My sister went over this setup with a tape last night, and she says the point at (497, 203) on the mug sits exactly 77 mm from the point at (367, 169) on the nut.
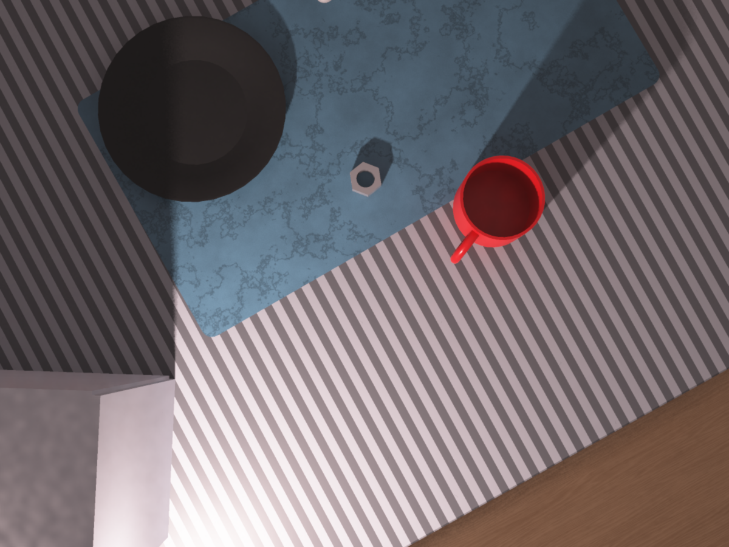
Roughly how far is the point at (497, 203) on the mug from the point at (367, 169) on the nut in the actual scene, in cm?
7.7

